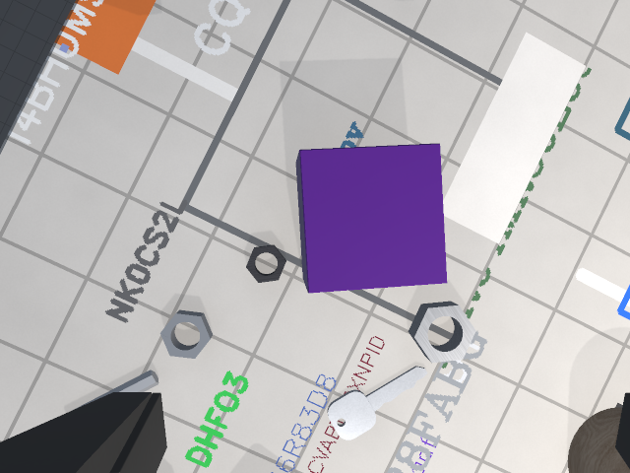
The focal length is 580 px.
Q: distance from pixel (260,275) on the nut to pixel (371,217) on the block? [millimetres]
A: ~69 millimeters
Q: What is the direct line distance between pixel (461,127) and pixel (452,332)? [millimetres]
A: ~100 millimeters
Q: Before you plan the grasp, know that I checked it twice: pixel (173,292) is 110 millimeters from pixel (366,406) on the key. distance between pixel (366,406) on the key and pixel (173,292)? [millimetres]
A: 110 millimeters
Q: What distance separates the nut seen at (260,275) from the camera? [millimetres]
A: ~277 millimeters
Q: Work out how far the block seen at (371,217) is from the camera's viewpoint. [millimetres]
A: ~231 millimeters
